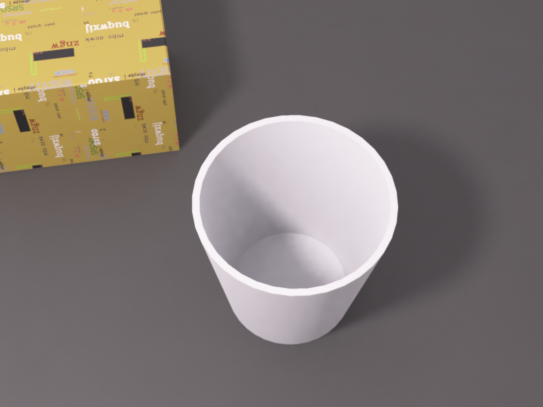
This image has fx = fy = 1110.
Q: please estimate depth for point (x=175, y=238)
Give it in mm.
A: 567
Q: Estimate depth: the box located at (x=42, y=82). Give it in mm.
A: 526
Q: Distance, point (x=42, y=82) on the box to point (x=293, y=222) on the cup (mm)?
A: 142
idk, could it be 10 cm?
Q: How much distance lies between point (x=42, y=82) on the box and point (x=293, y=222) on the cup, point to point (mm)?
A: 142
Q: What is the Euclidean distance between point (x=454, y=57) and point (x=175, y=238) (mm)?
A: 191
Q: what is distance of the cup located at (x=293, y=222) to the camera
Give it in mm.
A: 558
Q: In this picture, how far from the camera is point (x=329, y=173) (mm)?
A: 519
